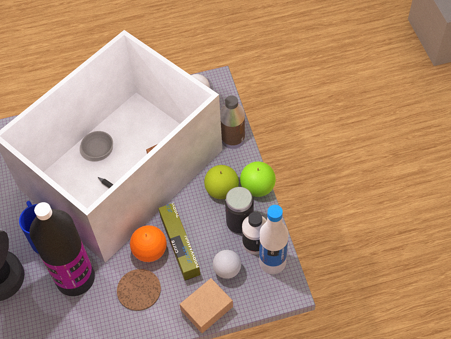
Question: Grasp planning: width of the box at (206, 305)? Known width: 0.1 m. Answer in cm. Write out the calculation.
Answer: Physical span: about 10.0 cm (given)
No estimate is needed, so the answer is 10.0 cm.
